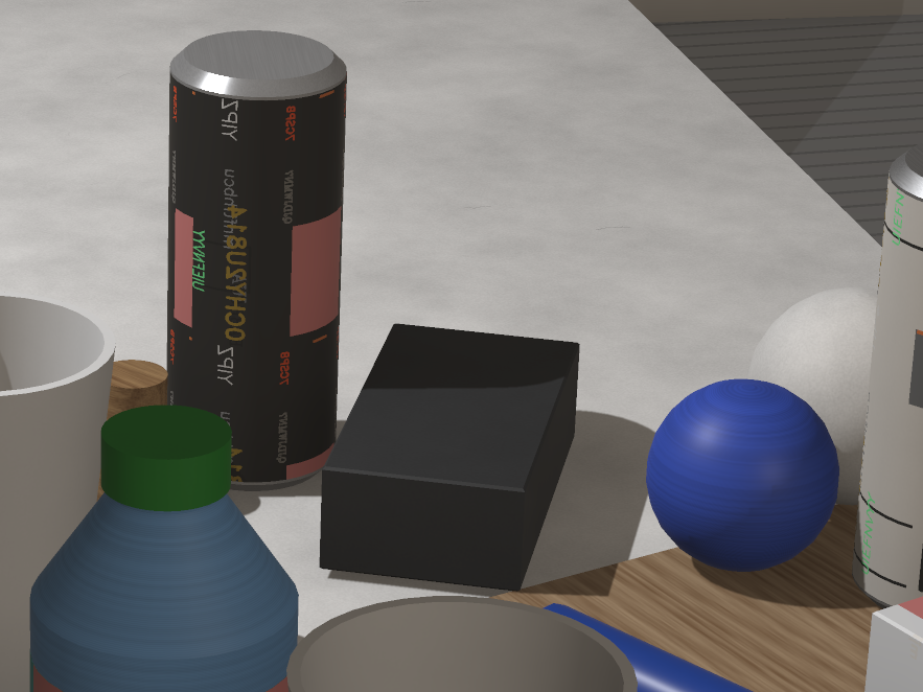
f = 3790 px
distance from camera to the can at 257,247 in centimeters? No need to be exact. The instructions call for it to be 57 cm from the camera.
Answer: 113 cm.
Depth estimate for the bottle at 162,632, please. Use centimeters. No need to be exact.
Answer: 86 cm.
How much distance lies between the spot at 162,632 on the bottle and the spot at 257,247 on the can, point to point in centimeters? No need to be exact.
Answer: 29 cm.
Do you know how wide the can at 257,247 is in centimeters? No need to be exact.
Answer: 5 cm.
